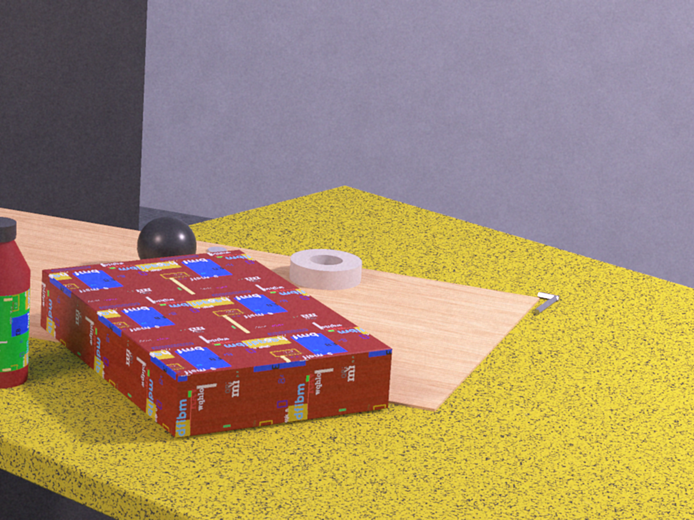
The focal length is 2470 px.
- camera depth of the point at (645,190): 14.9 ft.
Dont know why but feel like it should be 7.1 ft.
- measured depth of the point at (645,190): 14.9 ft.
